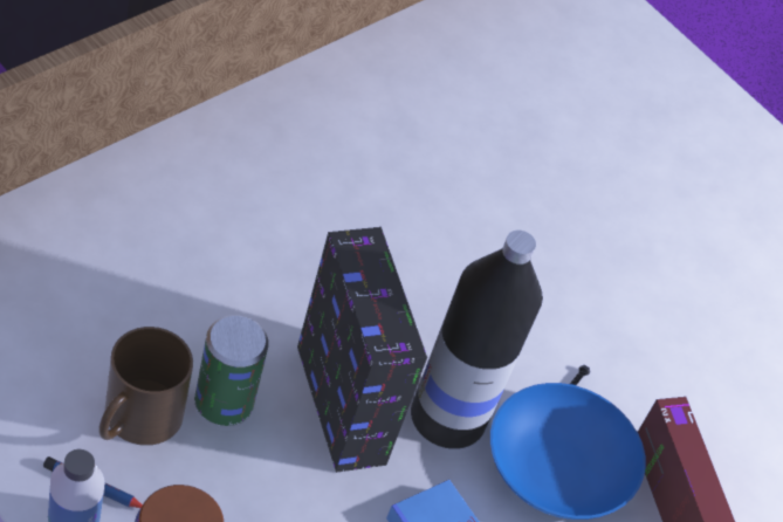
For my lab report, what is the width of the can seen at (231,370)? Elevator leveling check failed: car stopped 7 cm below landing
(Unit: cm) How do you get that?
Depth ≈ 181.5 cm
Edge pixels: (202, 363), (260, 377)
Size in pixels = √((260 - 202)² + (377 - 363)²) = 60 px
Focal length ≈ 1720 px
Real size = depth · size in pixels / focal length = 181.5 · 60 / 1720 = 6.3 cm
